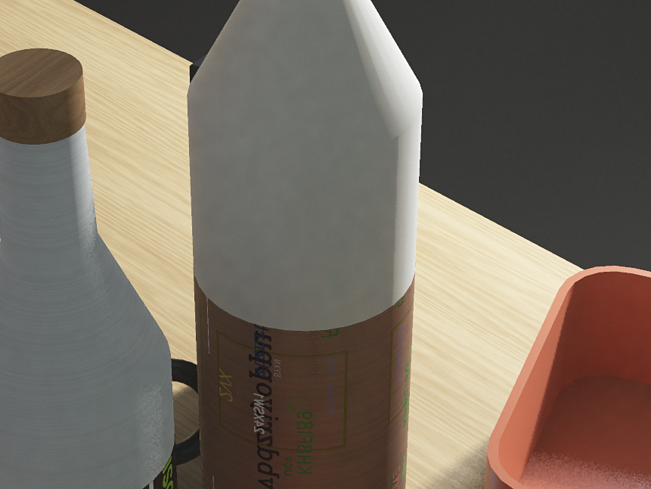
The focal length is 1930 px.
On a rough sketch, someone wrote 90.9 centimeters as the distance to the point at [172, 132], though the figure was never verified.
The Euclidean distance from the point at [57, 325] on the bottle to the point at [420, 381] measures 35.1 centimeters.
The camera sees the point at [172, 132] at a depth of 113.3 centimeters.
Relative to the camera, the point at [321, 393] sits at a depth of 75 centimeters.
